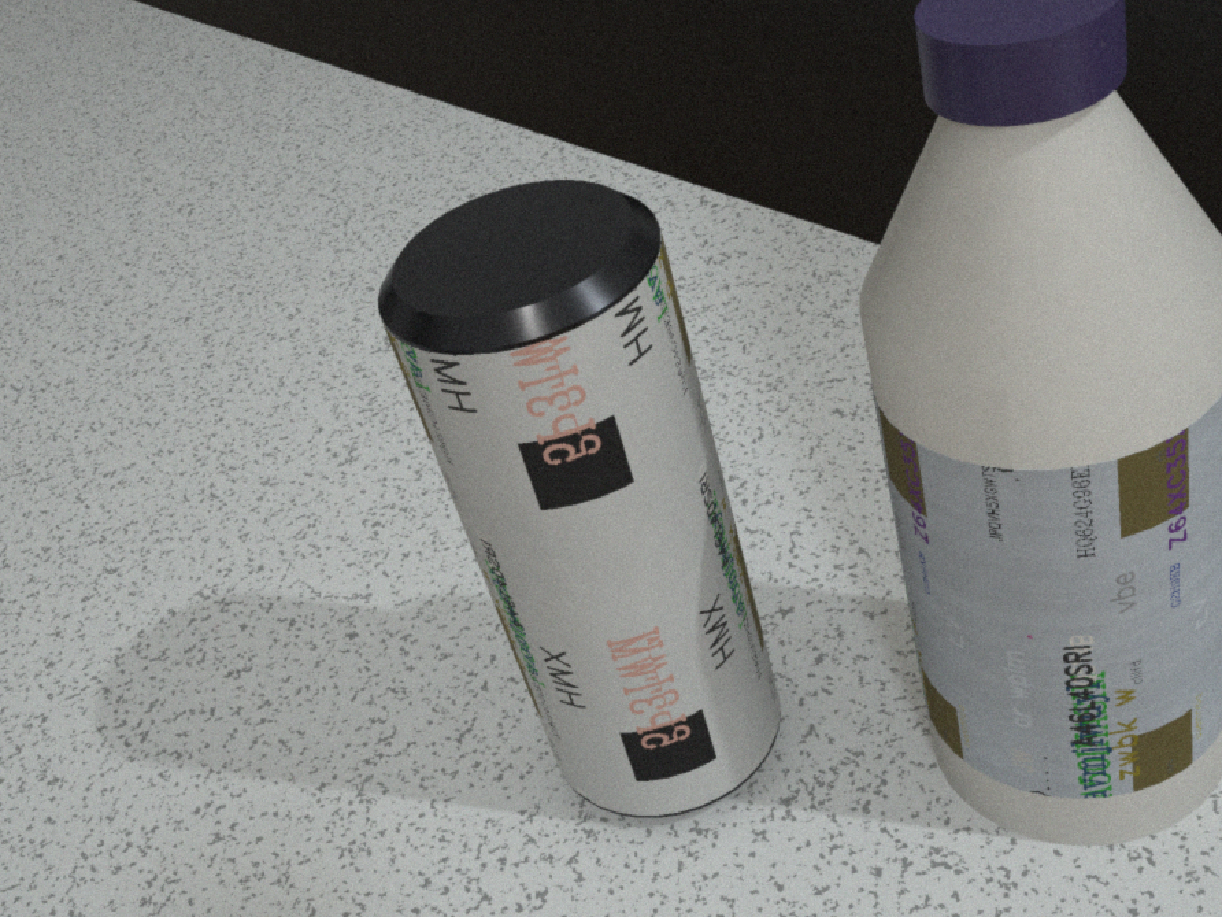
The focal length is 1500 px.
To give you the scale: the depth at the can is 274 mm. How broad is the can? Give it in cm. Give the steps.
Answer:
Depth ≈ 27.4 cm (given)
Endpoints: (473, 549), (716, 452)
Span in pixels = sqrt((716 - 473)^2 + (549 - 452)^2) = 262 px
Actual span = depth * span in pixels / focal length = 27.4 * 262 / 1500 = 4.8 cm
